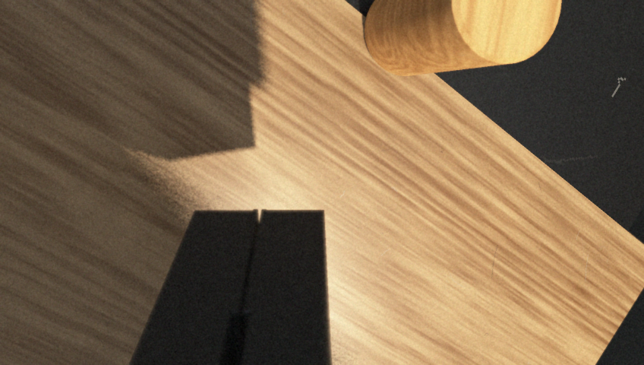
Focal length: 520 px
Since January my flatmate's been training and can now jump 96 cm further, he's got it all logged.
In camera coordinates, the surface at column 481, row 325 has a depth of 18.6 cm.
